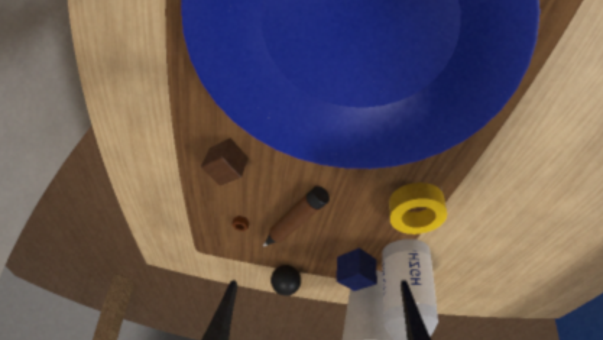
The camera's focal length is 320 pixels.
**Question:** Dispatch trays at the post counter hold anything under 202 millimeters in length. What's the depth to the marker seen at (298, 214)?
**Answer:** 292 millimeters

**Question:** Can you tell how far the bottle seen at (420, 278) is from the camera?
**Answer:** 295 millimeters

